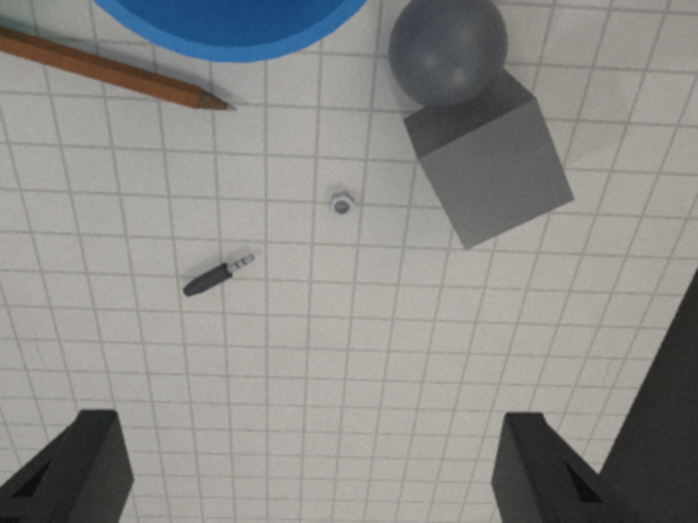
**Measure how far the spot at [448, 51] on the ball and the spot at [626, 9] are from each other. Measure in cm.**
The spot at [448, 51] on the ball and the spot at [626, 9] are 8.2cm apart.

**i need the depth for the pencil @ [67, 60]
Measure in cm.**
The scene depth at the pencil @ [67, 60] is 20.1cm.

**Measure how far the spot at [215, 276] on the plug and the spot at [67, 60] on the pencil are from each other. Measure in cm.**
The direct distance between the spot at [215, 276] on the plug and the spot at [67, 60] on the pencil works out to 10.4cm.

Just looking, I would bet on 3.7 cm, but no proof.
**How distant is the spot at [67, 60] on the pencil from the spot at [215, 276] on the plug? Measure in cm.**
The spot at [215, 276] on the plug and the spot at [67, 60] on the pencil are 10.4cm apart.

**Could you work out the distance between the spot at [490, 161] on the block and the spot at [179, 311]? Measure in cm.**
Between the spot at [490, 161] on the block and the spot at [179, 311], the distance is 16.3cm.

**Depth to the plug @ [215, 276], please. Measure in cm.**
The camera sees the plug @ [215, 276] at a depth of 25.5cm.

